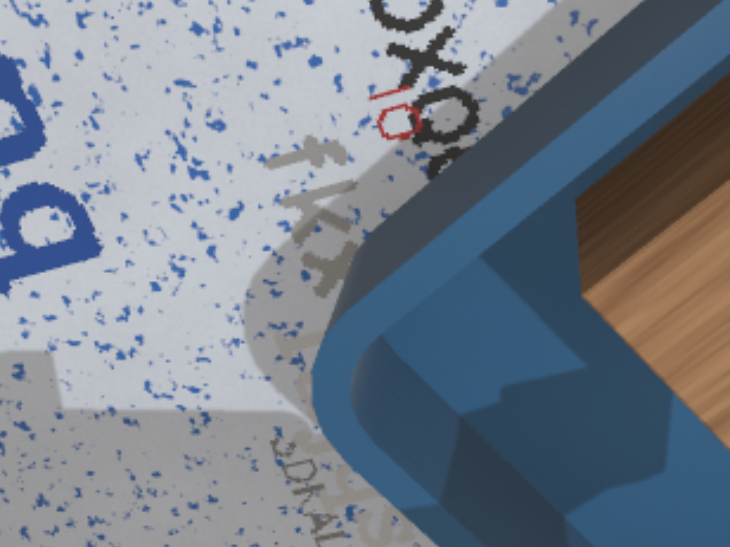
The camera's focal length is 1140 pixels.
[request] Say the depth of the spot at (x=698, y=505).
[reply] ~20 cm
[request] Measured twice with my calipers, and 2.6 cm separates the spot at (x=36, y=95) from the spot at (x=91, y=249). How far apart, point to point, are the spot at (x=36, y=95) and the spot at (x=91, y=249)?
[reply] 2.6 cm
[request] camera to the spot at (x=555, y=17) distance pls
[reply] ~16.9 cm
